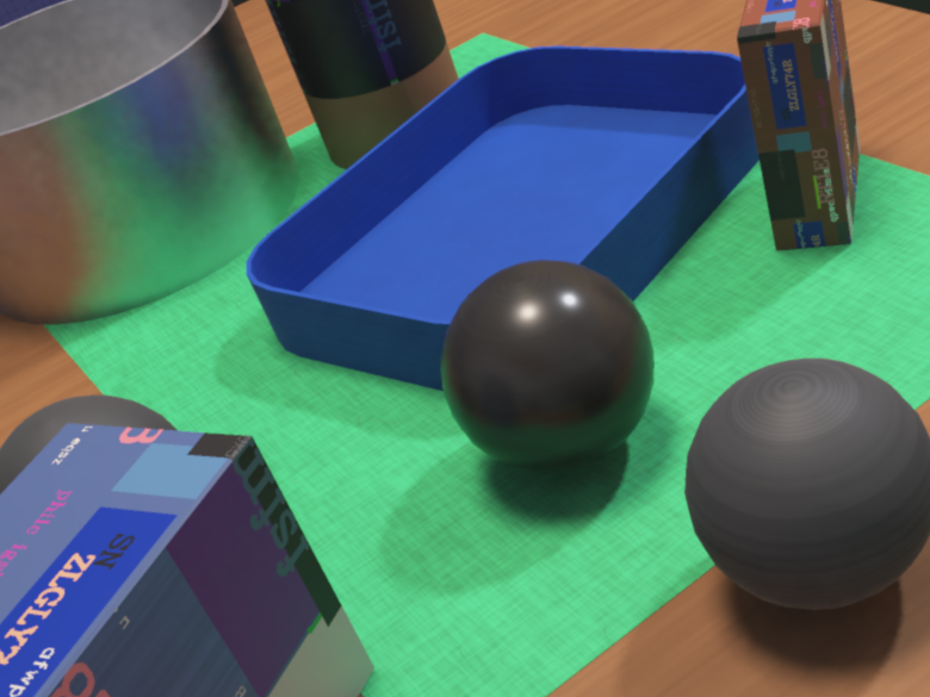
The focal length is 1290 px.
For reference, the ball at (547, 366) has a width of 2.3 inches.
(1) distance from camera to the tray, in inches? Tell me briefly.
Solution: 20.2 inches.
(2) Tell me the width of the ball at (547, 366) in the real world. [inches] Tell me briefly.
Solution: 2.3 inches
